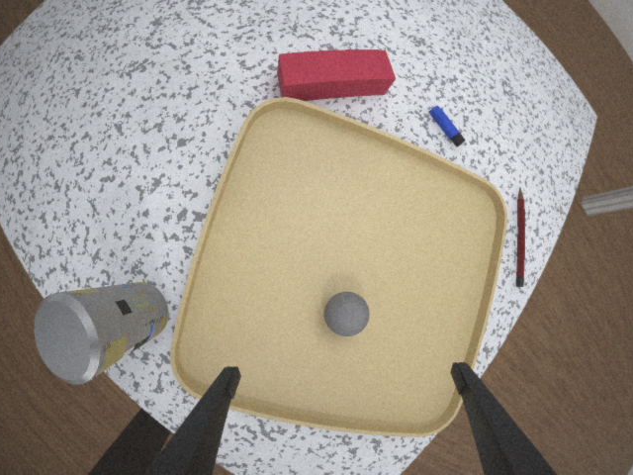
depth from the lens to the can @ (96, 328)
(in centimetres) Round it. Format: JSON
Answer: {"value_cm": 13}
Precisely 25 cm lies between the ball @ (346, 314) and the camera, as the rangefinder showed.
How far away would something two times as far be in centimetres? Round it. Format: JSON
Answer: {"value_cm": 50}
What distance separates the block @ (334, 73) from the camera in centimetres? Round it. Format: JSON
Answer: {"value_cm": 28}
